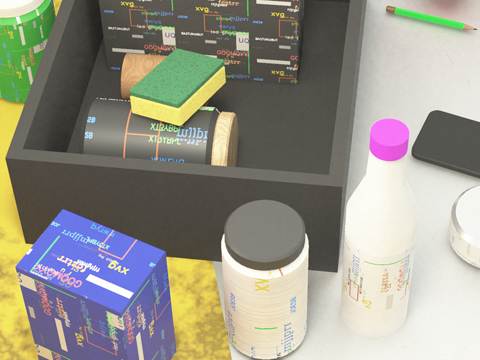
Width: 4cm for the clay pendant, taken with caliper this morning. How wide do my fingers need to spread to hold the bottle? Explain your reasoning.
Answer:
Depth ≈ 102.9 cm
Opposite edges: (345, 225), (416, 230)
Size in pixels = √((416 - 345)² + (230 - 225)²) = 71 px
Focal length ≈ 1250 px
True size = depth · size in pixels / focal length = 102.9 · 71 / 1250 = 5.8 cm
